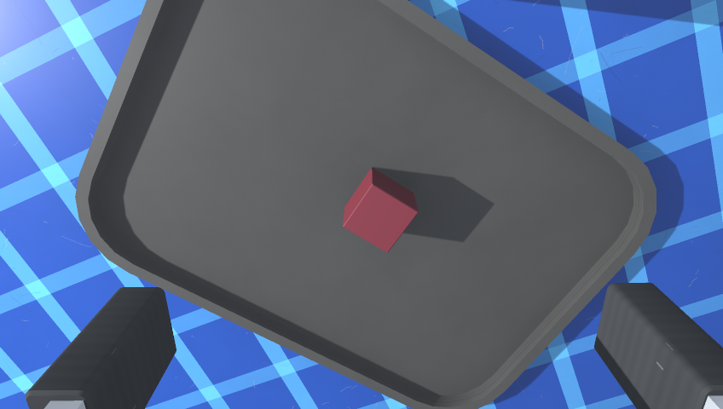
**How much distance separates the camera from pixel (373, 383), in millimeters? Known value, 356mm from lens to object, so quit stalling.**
356mm

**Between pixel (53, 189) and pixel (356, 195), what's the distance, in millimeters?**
210mm

